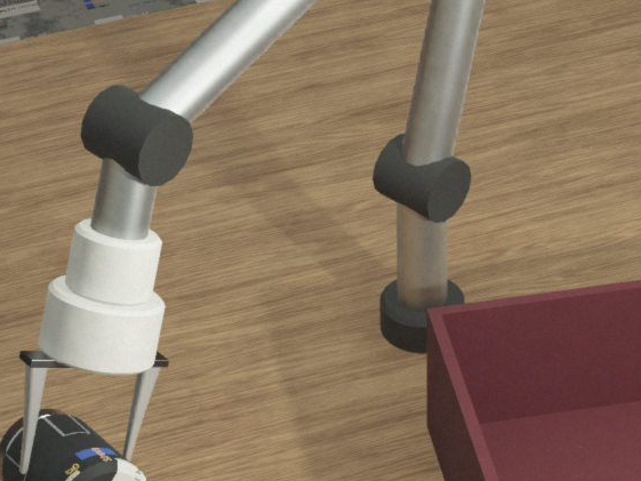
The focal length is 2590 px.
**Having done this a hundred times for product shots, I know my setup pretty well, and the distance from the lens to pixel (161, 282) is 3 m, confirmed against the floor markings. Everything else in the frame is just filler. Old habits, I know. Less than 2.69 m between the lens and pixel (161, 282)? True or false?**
false

